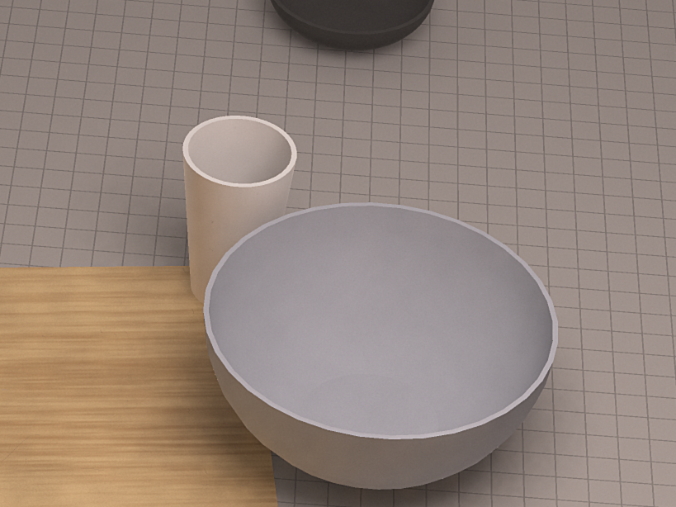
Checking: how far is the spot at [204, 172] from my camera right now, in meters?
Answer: 1.92 metres
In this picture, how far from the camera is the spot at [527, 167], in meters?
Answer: 2.07 metres
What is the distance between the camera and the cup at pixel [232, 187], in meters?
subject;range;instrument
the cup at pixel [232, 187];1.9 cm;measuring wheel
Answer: That 1.9 cm doesn't fit this picture. I'd estimate 1.87 metres.
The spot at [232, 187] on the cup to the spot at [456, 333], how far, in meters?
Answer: 0.16 metres
